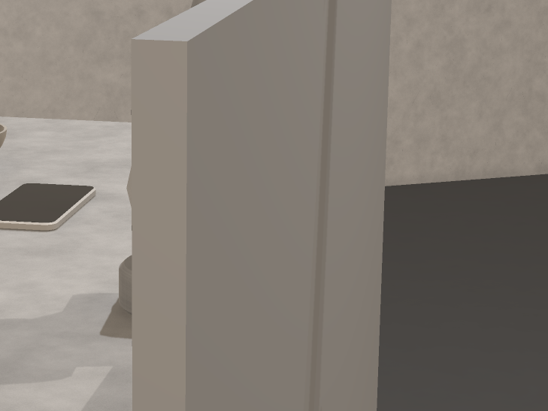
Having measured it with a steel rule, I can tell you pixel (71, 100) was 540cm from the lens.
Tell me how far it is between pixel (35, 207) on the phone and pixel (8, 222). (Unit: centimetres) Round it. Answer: approximately 6cm
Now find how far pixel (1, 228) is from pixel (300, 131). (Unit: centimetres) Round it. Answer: approximately 63cm
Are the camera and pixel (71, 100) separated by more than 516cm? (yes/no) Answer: yes
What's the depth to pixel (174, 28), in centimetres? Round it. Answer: approximately 63cm
